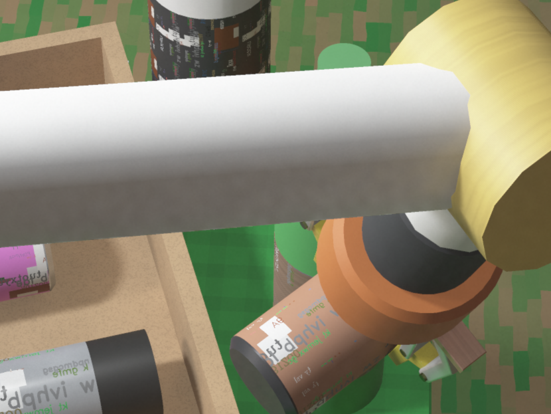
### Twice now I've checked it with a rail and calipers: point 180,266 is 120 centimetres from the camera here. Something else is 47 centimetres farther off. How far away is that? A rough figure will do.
167 centimetres

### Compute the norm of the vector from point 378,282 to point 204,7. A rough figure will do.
Roughly 50 centimetres

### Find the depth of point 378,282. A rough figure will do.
Roughly 76 centimetres

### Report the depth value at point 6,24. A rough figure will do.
Roughly 249 centimetres

